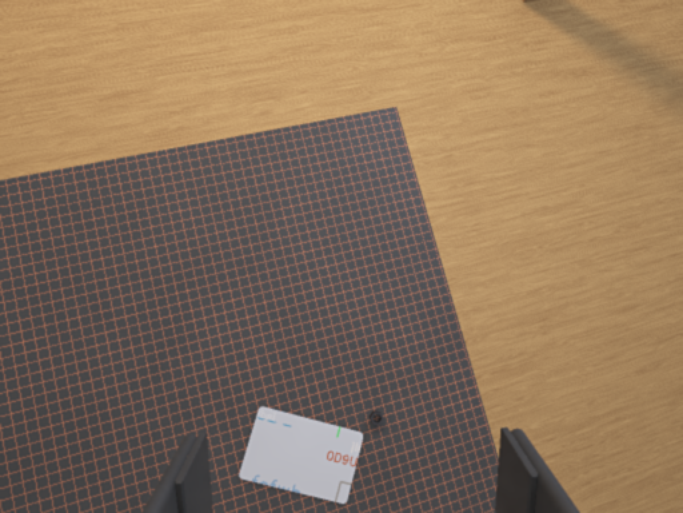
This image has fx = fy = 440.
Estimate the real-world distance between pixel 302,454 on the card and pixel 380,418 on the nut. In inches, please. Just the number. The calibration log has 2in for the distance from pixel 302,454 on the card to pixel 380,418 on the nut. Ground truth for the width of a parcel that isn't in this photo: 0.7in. 2
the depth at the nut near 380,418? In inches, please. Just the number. 10.4
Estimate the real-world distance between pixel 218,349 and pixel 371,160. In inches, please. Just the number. 6
